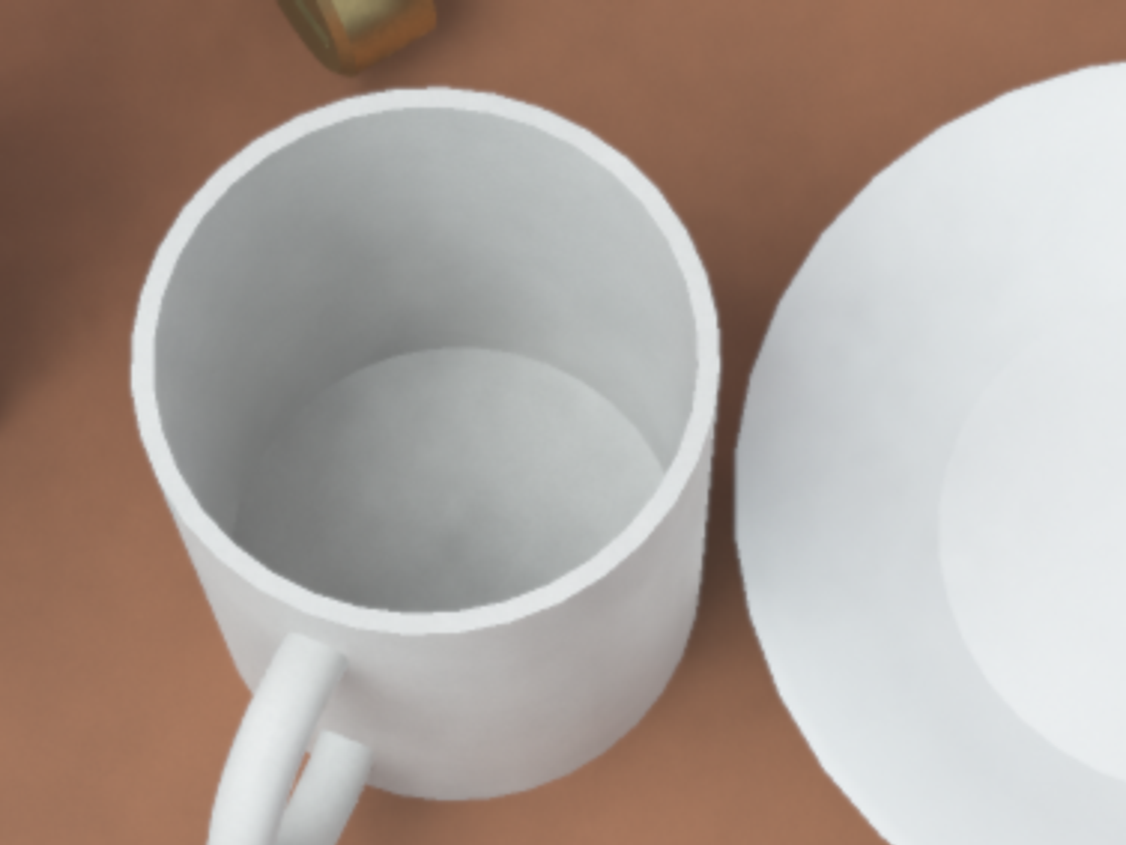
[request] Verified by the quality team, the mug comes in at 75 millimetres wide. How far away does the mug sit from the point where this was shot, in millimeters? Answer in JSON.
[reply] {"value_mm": 514}
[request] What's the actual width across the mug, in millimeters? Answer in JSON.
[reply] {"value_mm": 75}
